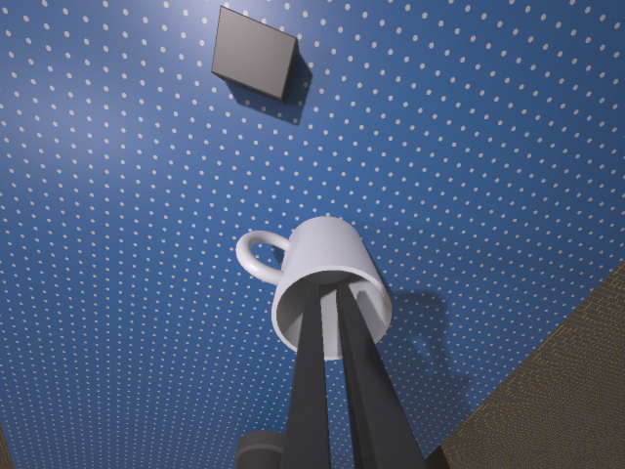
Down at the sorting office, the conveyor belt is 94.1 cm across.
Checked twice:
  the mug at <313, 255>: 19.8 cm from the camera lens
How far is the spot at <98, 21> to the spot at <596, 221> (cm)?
60.8 cm

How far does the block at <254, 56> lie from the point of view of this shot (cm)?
19.8 cm

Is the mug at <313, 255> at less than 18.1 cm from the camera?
no

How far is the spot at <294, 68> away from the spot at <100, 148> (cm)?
23.8 cm

